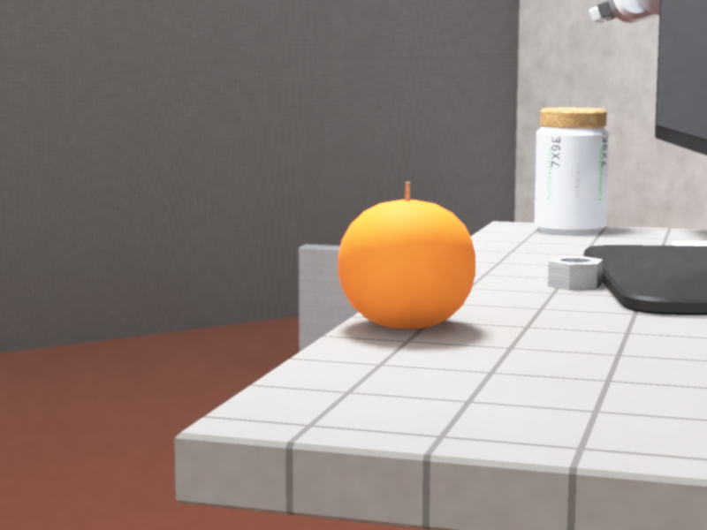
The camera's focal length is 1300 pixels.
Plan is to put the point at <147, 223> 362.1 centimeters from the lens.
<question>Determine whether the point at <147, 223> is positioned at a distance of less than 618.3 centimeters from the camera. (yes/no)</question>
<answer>Yes.</answer>
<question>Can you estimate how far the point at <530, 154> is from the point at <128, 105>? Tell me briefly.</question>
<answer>About 161.9 centimeters, straight-line.</answer>
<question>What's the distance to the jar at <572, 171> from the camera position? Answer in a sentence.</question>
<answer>I'd say 107.7 centimeters.</answer>
